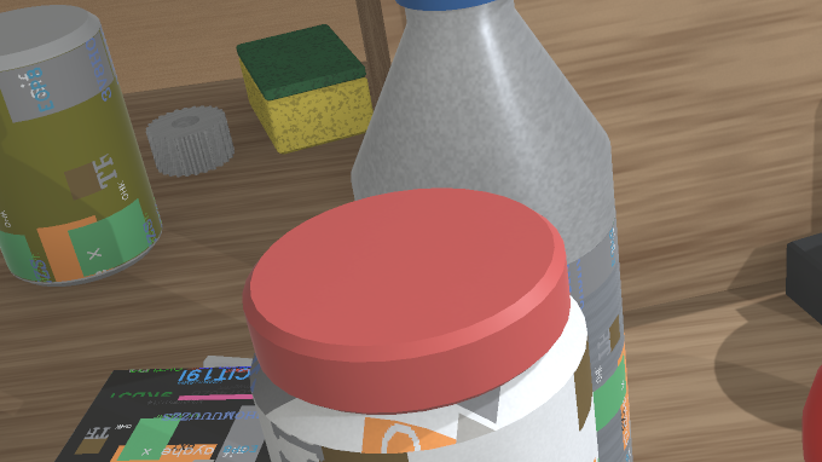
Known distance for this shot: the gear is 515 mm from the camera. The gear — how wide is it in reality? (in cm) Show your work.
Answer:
Depth ≈ 51.5 cm (as stated)
Endpoints: (152, 151), (229, 131)
Apparent size = √((229 − 152)² + (151 − 131)²) = 80 px
Focal length ≈ 1190 px
Physical size = depth × apparent size ÷ focal length = 51.5 × 80 ÷ 1190 = 3.5 cm
